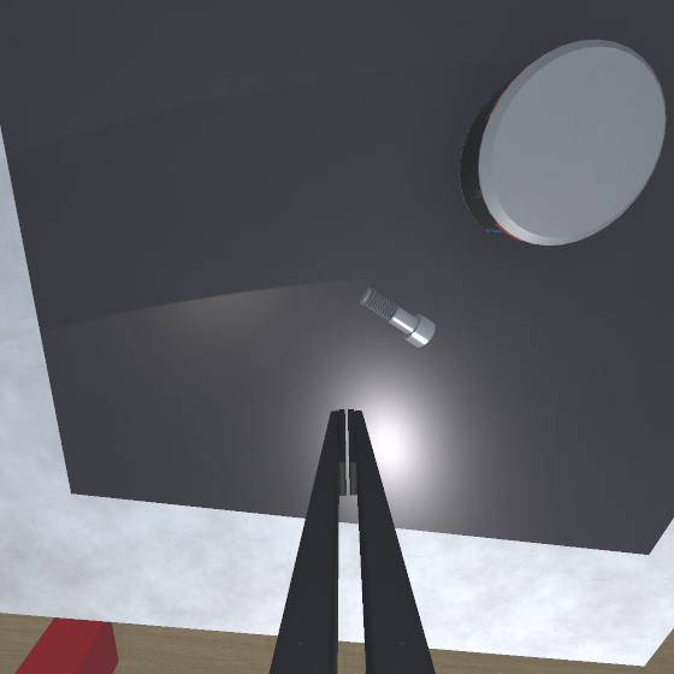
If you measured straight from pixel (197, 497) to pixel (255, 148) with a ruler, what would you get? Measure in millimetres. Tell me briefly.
Roughly 263 millimeters.
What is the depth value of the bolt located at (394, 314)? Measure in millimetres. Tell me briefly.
198 millimeters, roughly.
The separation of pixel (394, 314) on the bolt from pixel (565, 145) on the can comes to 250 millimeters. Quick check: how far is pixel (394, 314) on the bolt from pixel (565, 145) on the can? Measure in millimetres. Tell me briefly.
250 millimeters
